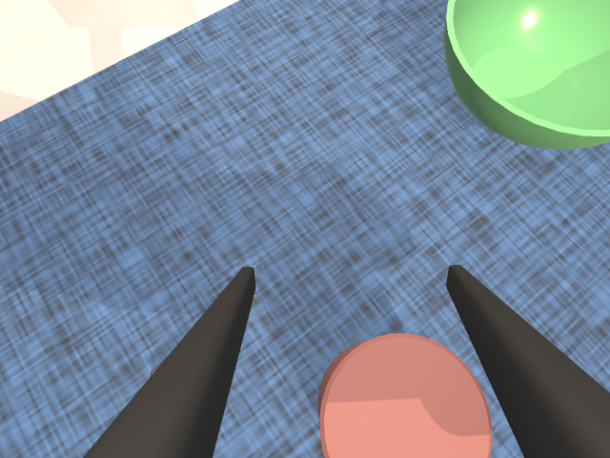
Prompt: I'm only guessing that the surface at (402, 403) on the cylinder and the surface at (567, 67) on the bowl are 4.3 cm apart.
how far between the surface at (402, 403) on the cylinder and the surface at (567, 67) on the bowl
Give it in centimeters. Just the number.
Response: 20.6

